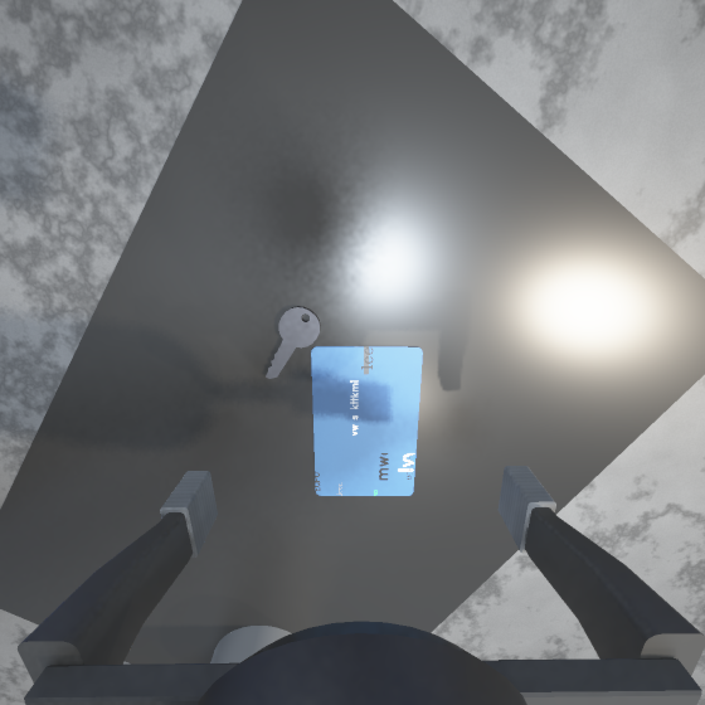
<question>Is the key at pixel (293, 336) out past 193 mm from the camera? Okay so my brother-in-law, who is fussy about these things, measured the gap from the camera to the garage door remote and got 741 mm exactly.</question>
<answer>no</answer>
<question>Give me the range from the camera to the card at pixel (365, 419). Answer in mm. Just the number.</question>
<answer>176</answer>
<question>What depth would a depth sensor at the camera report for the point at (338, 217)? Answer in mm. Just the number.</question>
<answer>148</answer>
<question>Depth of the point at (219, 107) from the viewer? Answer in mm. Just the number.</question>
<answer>136</answer>
